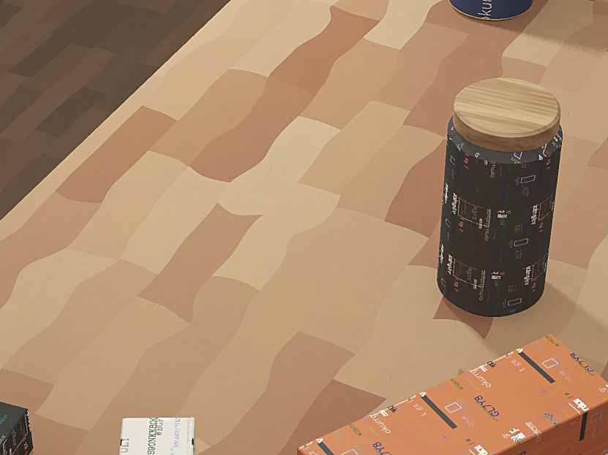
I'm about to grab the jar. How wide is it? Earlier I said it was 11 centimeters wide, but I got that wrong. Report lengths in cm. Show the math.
Depth ≈ 112.1 cm
Endpoints: (443, 193), (553, 201)
Size in pixels = sqrt((553 - 443)^2 + (201 - 193)^2) = 110 px
Focal length ≈ 1710 px
Physical size = depth * size in pixels / focal length = 112.1 * 110 / 1710 = 7.2 cm
